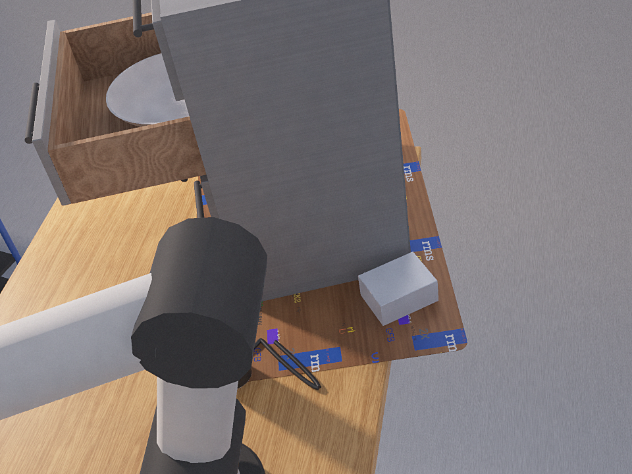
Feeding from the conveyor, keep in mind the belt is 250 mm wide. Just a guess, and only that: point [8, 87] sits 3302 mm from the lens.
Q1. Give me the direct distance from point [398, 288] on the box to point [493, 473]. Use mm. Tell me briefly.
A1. About 946 mm.

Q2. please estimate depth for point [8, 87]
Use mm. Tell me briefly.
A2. The camera is 3502 mm from point [8, 87].

